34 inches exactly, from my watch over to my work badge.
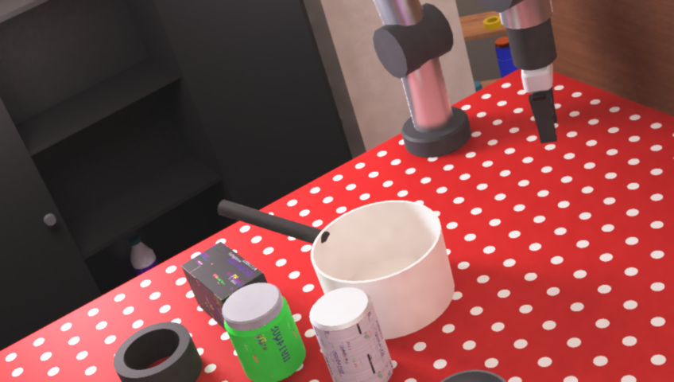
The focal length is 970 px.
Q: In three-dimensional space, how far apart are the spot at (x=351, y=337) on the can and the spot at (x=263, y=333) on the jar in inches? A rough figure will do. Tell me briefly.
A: My estimate is 5 inches.
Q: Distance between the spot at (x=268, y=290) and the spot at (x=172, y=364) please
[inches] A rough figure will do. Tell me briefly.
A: It comes to 6 inches.
